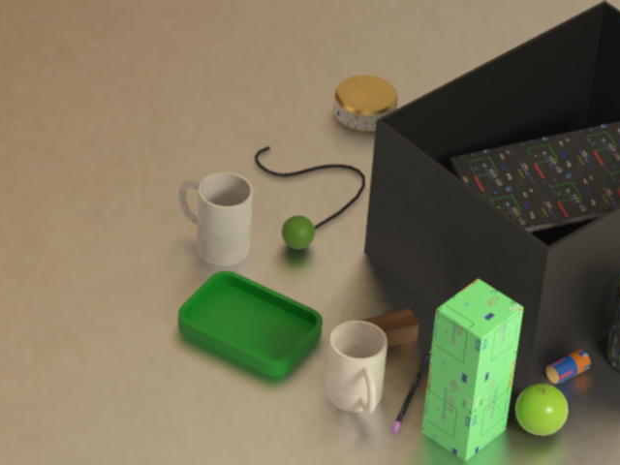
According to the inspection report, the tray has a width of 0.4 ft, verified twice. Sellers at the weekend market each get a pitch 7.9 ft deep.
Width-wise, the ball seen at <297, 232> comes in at 0.1 ft.
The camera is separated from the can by 9.3 ft.
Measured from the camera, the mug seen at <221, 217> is 8.7 ft away.
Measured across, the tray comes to 0.4 ft.
